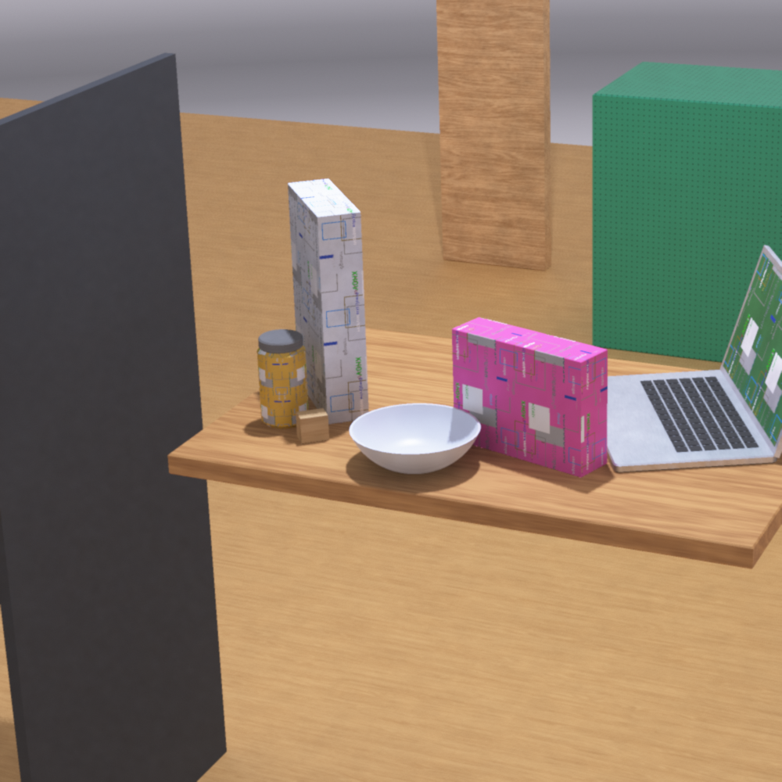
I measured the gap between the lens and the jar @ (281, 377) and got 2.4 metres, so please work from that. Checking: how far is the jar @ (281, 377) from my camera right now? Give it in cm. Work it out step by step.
Depth = 240.0 cm (your figure)
There's nothing to calculate: the depth is 240.0 cm.
